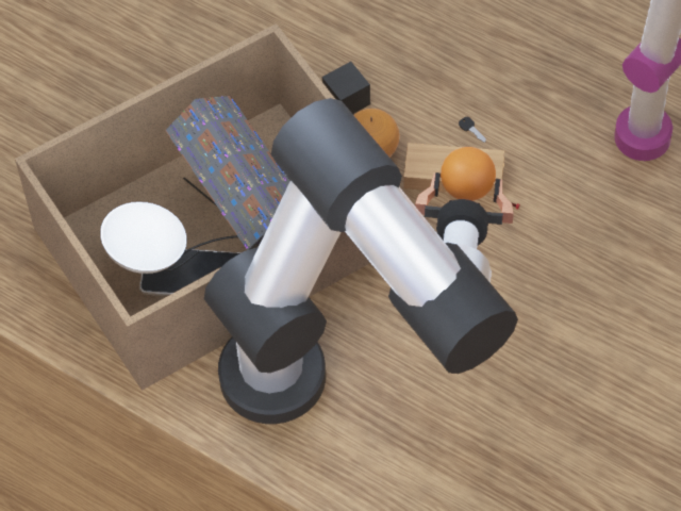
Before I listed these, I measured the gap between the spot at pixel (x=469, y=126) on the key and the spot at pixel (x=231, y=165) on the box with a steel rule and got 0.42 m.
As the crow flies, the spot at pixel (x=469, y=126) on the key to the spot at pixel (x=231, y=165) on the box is 0.42 m.
